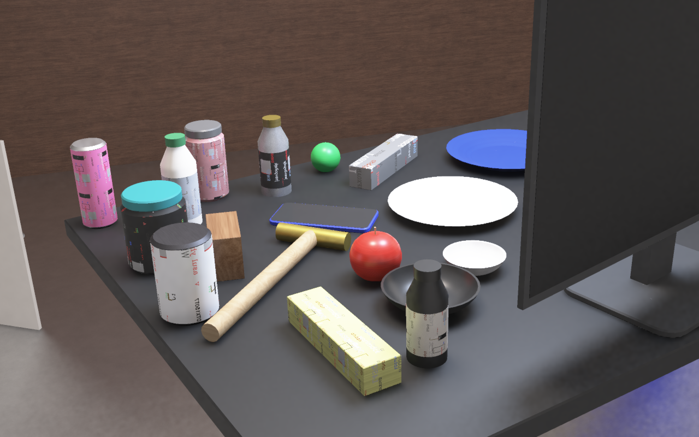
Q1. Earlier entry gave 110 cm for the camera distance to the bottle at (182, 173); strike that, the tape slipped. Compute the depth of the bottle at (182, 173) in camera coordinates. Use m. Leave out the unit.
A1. 1.281

